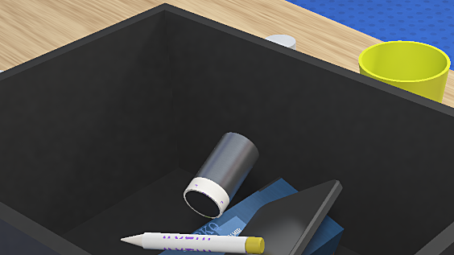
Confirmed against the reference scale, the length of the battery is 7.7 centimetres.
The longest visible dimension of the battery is 7.7 centimetres.
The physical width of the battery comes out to 3.6 centimetres.
